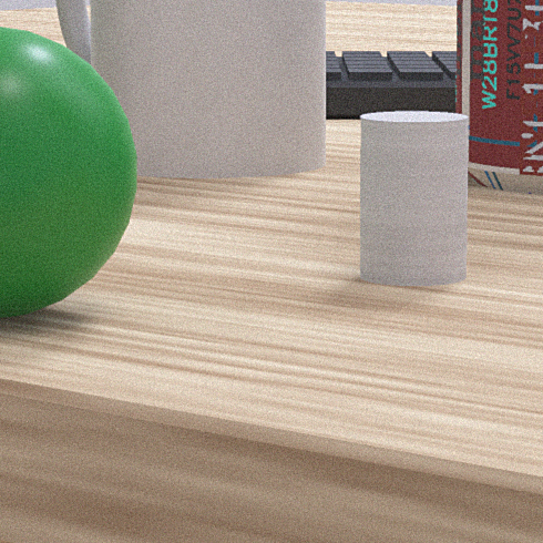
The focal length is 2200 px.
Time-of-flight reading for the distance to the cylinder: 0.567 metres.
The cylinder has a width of 0.028 metres.
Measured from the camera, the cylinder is 0.567 metres away.
